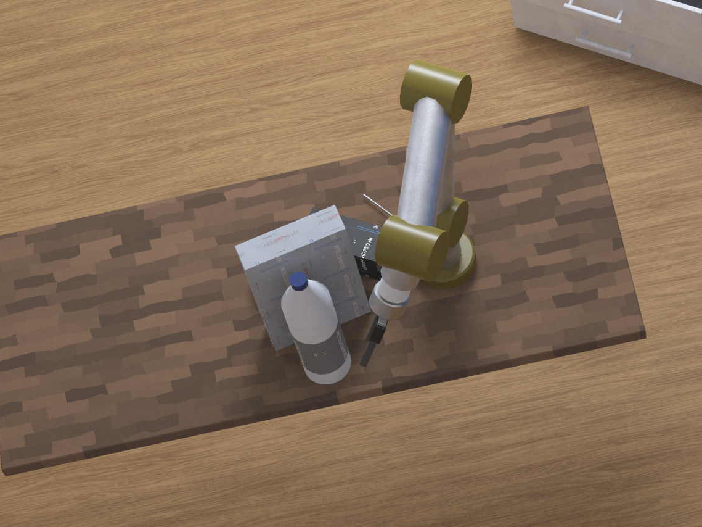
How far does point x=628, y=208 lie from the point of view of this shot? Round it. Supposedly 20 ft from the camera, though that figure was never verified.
18 ft

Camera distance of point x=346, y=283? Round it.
15 ft

